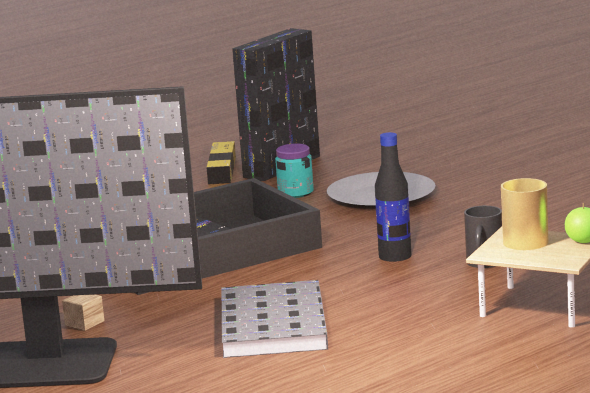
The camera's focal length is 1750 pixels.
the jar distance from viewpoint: 11.6 feet
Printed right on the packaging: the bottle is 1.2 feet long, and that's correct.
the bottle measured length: 1.2 feet
